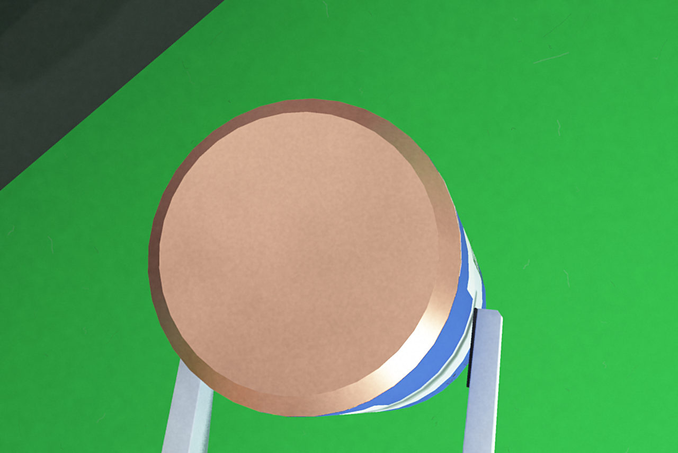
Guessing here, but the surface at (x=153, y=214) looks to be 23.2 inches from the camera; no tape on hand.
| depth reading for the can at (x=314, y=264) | 8.2 inches |
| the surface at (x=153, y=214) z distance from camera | 19.9 inches |
